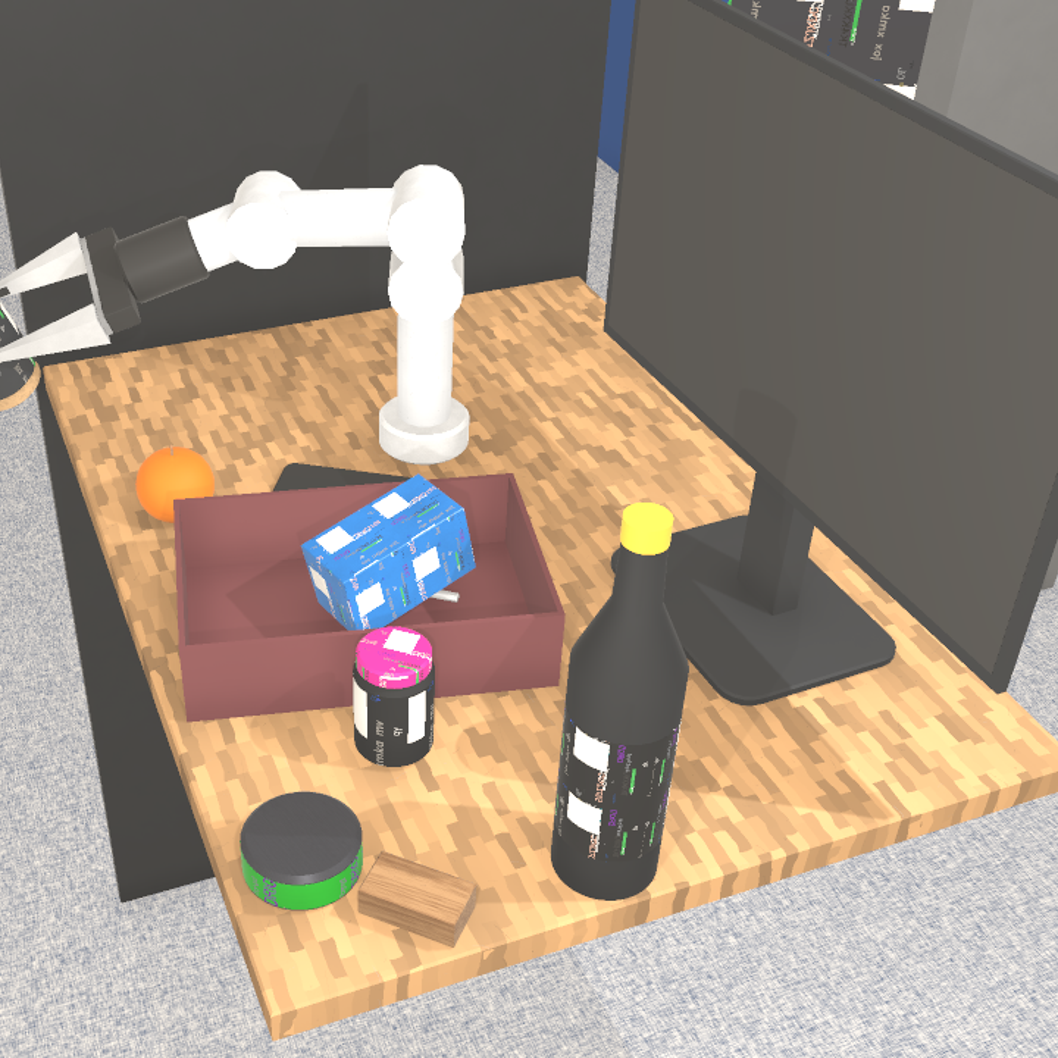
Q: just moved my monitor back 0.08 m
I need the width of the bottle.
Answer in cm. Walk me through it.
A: Distance from the camera ~ 93.2 cm
Opposite edges: (565, 691), (681, 710)
Apparent size = sqrt((681 - 565)**2 + (710 - 691)**2) = 118 px
Focal length ~ 1470 px
Actual size = distance from the camera * apparent size / focal length = 93.2 * 118 / 1470 = 7.5 cm
